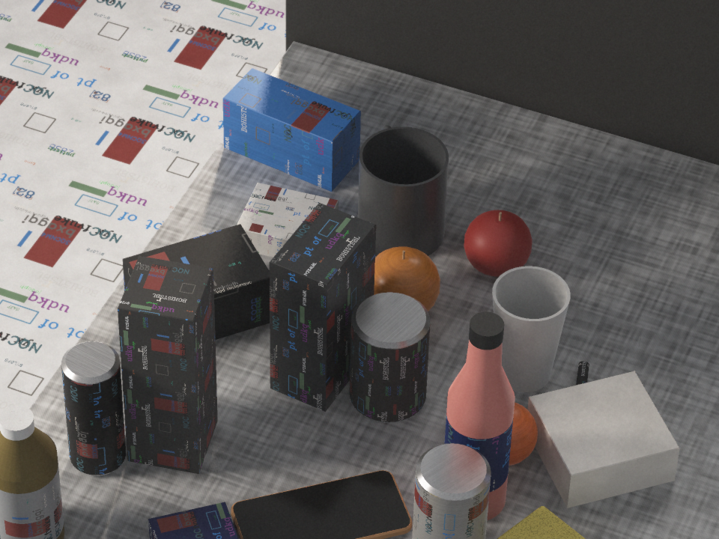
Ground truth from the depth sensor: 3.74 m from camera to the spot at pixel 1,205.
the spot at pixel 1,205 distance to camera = 3.74 m.
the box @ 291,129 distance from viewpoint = 2.51 m.
